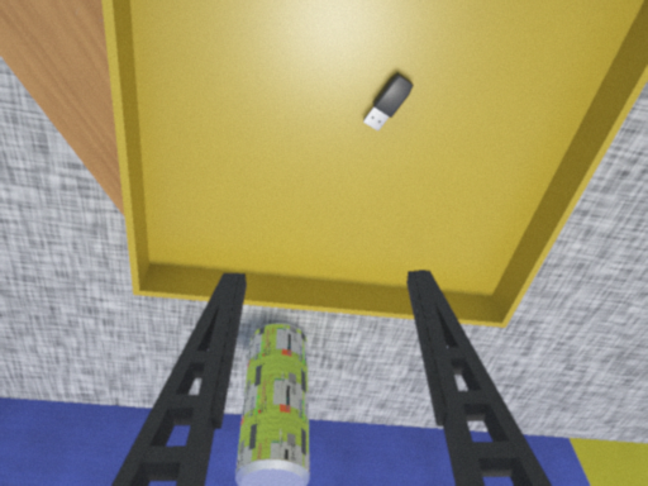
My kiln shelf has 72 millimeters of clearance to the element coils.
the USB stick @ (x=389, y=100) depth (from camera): 304 millimeters
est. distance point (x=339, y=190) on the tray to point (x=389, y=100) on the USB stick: 77 millimeters
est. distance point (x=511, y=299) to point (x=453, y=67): 190 millimeters
